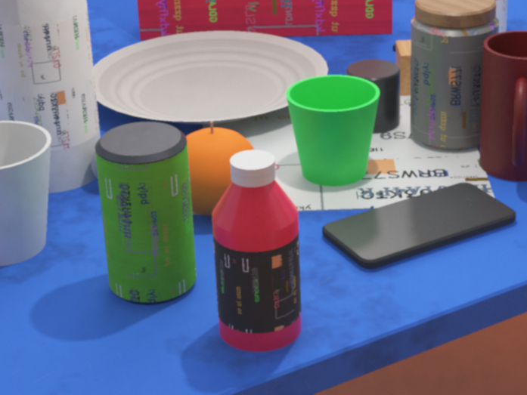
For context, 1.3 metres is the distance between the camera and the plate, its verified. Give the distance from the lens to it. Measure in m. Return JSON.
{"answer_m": 1.3}
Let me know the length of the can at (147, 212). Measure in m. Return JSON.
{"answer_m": 0.132}
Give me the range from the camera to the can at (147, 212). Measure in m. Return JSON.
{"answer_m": 0.875}
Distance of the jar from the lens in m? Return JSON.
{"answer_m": 1.087}
